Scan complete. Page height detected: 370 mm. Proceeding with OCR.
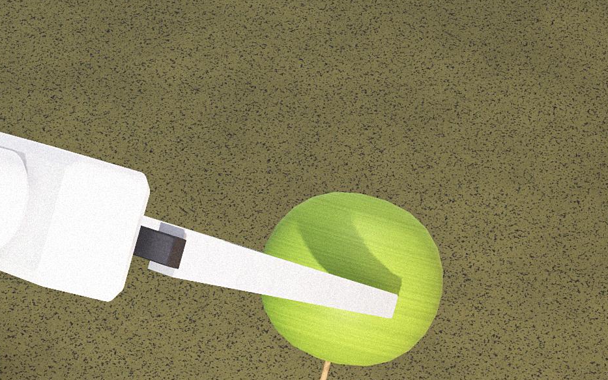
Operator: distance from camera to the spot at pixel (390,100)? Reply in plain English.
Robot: Maybe 1813 mm.
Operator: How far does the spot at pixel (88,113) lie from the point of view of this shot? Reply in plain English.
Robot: Estimated at 1809 mm.
